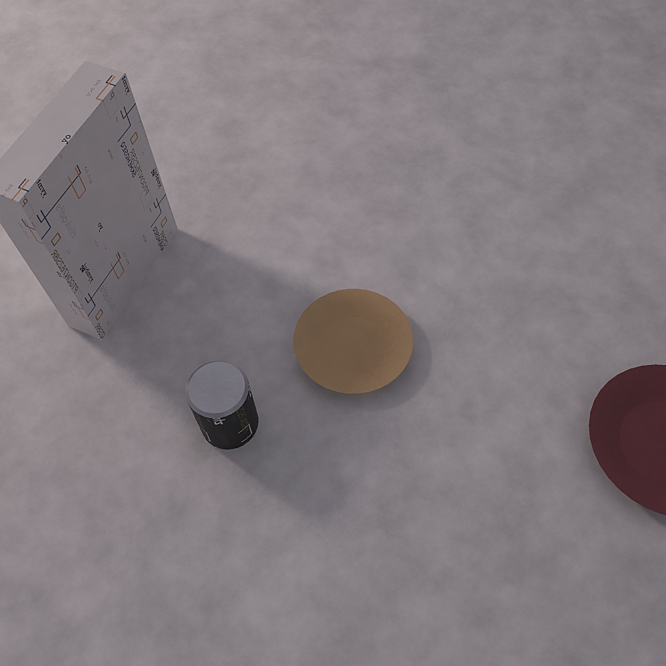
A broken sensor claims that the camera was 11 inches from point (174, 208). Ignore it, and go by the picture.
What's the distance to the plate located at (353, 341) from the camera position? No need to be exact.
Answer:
41 inches
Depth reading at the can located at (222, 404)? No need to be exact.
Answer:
34 inches
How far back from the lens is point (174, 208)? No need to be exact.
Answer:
46 inches
